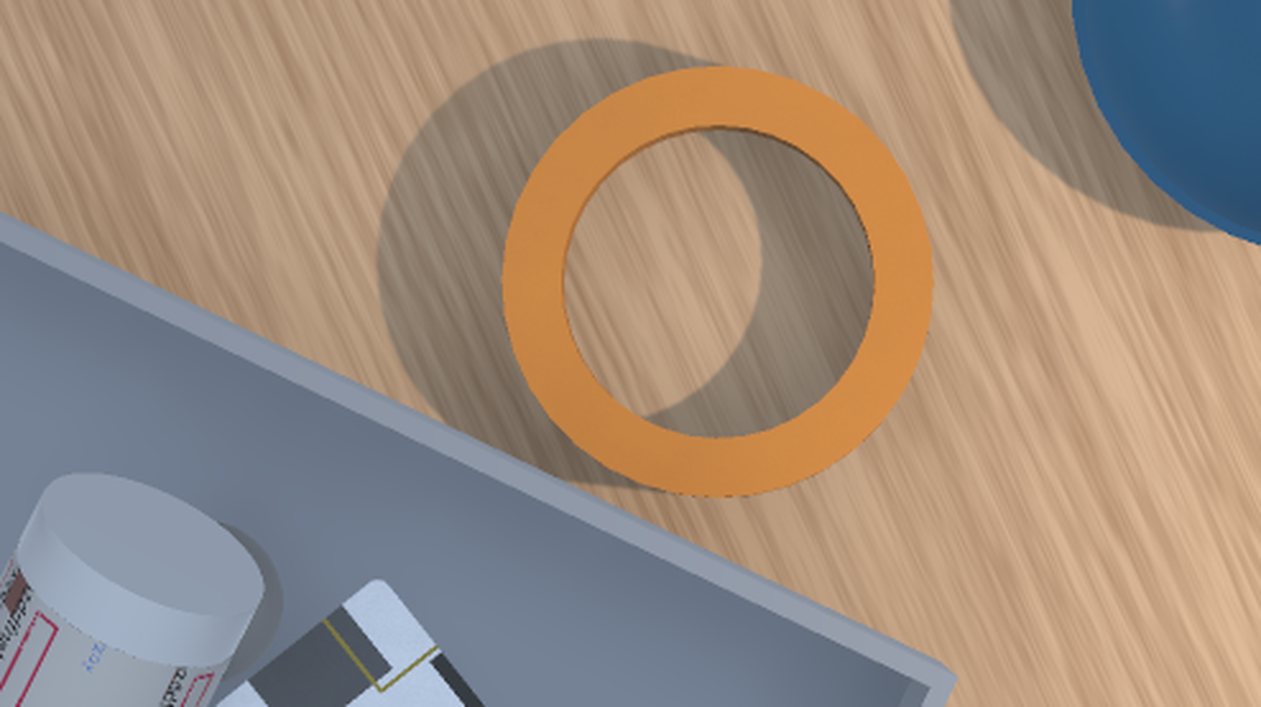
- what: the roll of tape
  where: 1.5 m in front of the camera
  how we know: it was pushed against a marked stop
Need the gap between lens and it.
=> Using the given value, 1.5 m.
